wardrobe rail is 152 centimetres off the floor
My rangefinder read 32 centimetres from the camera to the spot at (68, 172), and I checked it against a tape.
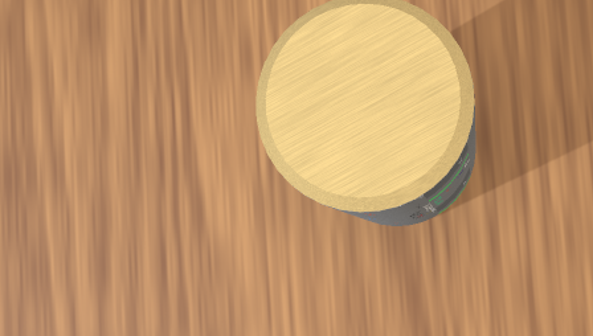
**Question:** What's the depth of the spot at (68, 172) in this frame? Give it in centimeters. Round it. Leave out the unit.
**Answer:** 32

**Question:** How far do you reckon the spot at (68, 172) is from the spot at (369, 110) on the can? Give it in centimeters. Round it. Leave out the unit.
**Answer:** 15

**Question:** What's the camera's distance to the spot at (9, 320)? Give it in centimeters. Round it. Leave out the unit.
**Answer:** 32

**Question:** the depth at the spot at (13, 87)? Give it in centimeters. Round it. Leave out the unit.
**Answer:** 33

